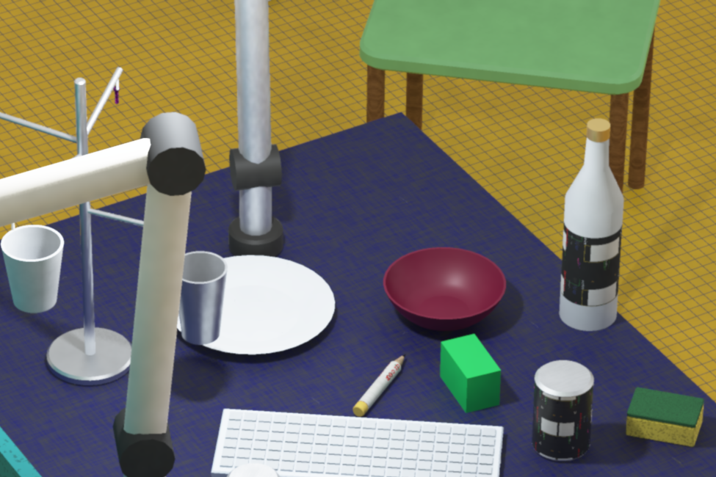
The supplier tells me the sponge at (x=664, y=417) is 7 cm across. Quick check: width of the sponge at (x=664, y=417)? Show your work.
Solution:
Physical size ≈ 7.0 cm (as stated)
So the width is 7.0 cm.
